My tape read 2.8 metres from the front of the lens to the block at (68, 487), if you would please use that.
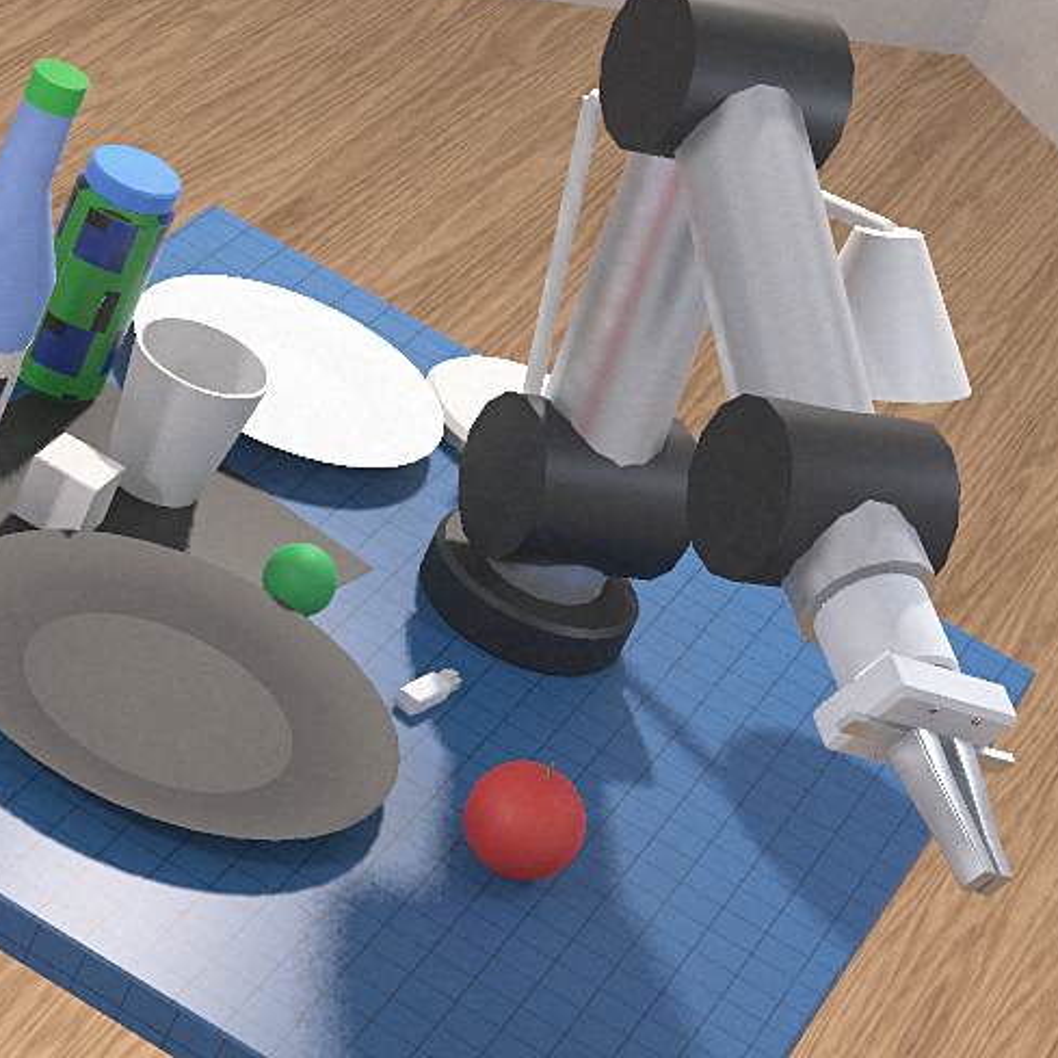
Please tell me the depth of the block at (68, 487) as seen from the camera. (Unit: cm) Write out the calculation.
Distance = 280.0 cm (given)
So the depth is 280.0 cm.
